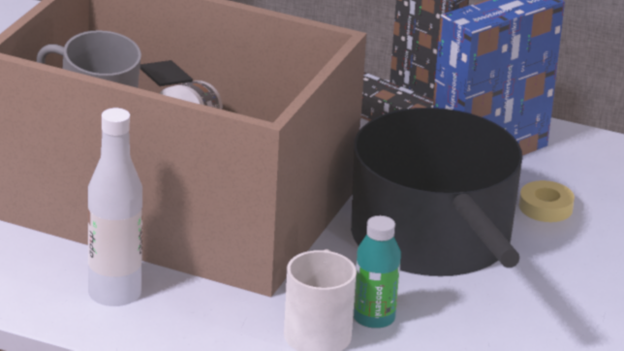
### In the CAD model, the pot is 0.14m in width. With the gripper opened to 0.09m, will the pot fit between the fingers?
No.

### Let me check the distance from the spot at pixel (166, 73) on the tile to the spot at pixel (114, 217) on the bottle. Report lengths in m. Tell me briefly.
Straight line: 0.21m.

